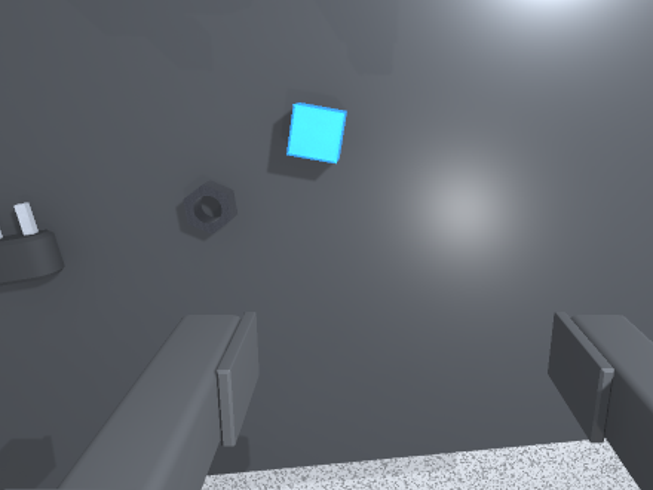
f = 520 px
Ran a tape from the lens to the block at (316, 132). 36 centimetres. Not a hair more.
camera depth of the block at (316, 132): 36 centimetres
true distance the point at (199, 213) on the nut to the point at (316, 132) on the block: 12 centimetres
